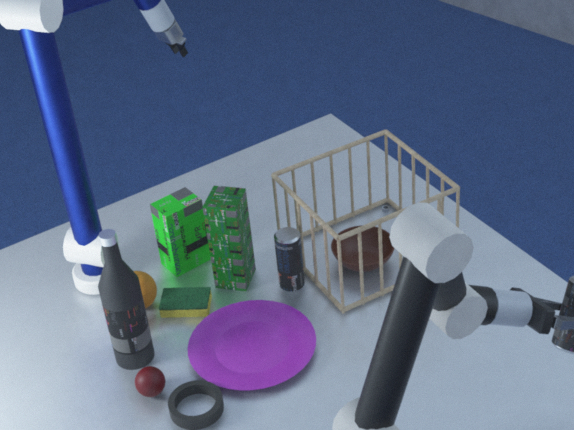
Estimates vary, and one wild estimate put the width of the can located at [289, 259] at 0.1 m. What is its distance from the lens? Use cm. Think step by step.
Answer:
Actual size ~ 5.1 cm
Edge pixels: (276, 260), (302, 258)
Size in the image = sqrt((302 - 276)**2 + (260 - 258)**2) = 26 px
Focal length ~ 1070 px
Depth = focal length * actual size / size in the image = 1070 * 5.1 / 26 = 209.9 cm
